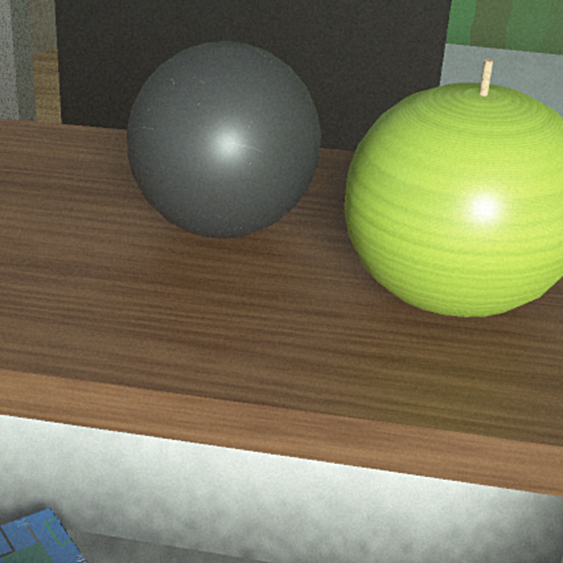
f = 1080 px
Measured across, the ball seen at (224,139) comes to 6 cm.
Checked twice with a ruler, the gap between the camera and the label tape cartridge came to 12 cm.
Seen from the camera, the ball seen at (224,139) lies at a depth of 34 cm.
